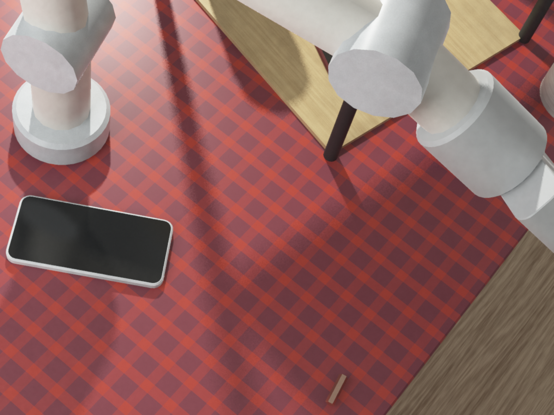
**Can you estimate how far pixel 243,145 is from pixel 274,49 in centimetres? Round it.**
12 cm

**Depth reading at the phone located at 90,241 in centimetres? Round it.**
95 cm

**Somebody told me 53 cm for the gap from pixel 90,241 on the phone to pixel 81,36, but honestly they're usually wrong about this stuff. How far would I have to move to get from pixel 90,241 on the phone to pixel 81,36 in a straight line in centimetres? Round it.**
20 cm

